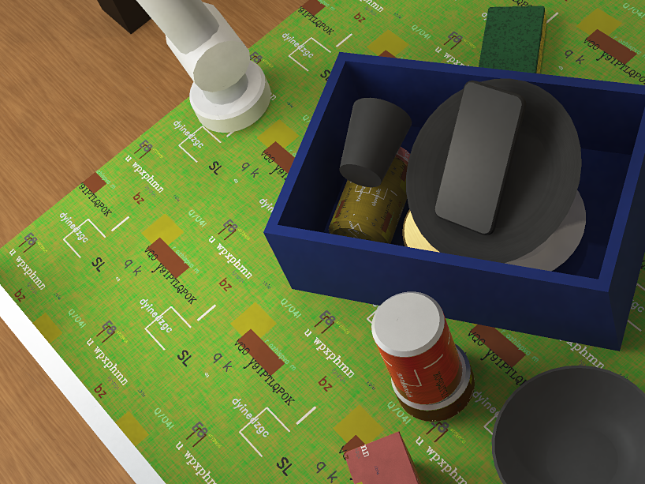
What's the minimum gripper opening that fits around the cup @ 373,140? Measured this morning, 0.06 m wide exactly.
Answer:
0.06 m
